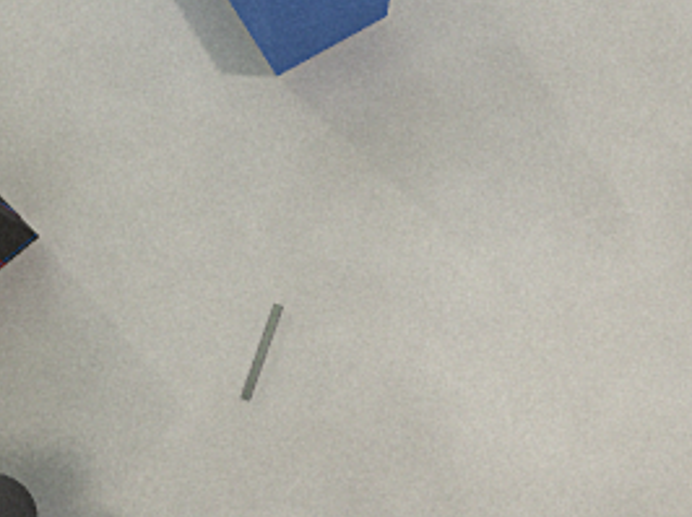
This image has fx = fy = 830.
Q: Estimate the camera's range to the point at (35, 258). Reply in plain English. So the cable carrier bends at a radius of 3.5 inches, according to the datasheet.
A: The point at (35, 258) is at a depth of 10.8 inches.
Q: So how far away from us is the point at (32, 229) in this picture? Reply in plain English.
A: The camera is separated from the point at (32, 229) by 10.8 inches.
